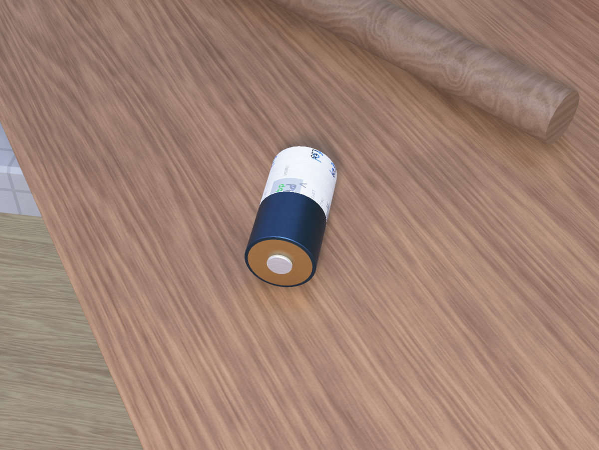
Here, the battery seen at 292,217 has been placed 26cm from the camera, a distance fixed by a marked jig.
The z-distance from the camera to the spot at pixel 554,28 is 37cm.
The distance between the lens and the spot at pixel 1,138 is 32cm.
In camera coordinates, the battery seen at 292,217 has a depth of 26cm.
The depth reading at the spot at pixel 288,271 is 26cm.
